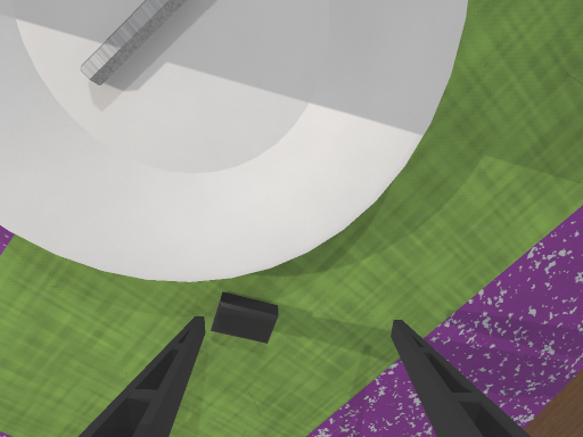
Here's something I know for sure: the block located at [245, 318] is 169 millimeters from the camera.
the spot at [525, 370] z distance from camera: 223 millimeters
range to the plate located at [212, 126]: 142 millimeters
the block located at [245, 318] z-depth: 169 millimeters
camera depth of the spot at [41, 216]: 131 millimeters
